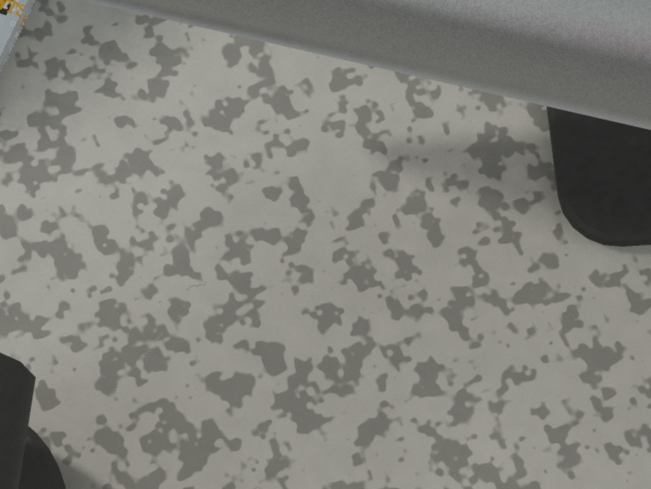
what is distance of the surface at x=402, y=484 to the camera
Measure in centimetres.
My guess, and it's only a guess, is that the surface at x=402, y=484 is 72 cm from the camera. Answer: 93.7 centimeters
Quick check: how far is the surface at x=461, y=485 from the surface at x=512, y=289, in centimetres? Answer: 9.2 centimeters
